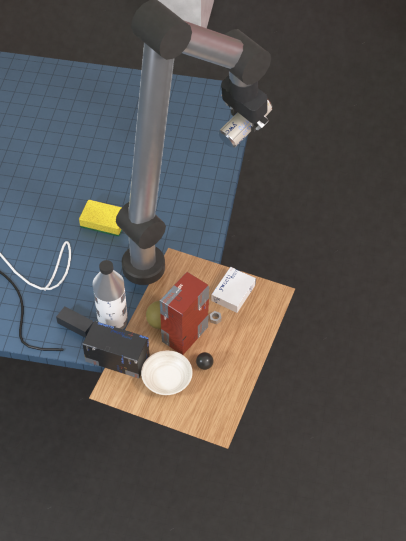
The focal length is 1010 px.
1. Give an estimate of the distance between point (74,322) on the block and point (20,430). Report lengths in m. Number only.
0.67
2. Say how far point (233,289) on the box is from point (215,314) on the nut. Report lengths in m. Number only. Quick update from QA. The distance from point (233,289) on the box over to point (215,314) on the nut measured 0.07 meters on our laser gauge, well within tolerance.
0.07
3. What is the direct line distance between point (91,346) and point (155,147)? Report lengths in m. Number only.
0.44
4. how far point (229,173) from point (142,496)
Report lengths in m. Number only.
0.85
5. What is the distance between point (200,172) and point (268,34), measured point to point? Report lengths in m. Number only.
1.31
